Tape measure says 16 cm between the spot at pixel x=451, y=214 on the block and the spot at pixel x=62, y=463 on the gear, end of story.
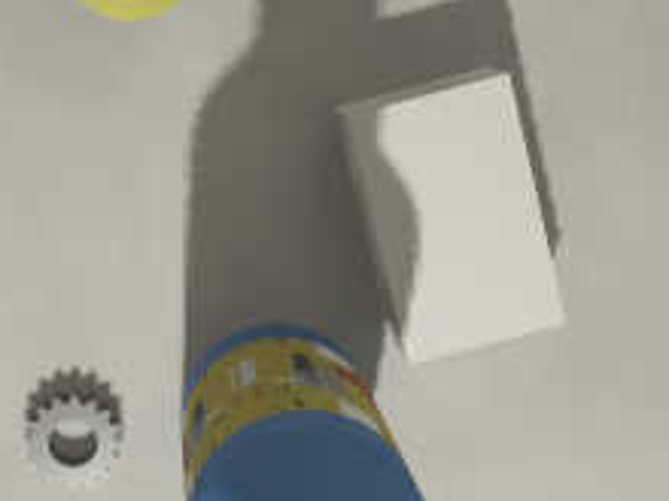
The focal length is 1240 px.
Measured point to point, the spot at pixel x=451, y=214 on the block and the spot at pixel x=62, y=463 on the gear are 16 cm apart.
